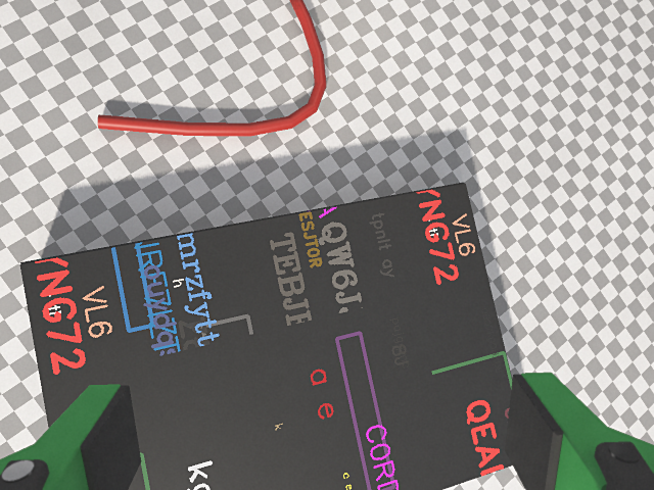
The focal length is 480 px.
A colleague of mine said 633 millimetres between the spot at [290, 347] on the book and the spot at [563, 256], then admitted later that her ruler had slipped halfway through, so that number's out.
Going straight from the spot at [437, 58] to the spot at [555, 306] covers 154 millimetres.
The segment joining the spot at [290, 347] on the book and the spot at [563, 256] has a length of 167 millimetres.
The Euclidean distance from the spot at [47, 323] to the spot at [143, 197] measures 69 millimetres.
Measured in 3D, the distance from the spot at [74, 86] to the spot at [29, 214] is 64 millimetres.
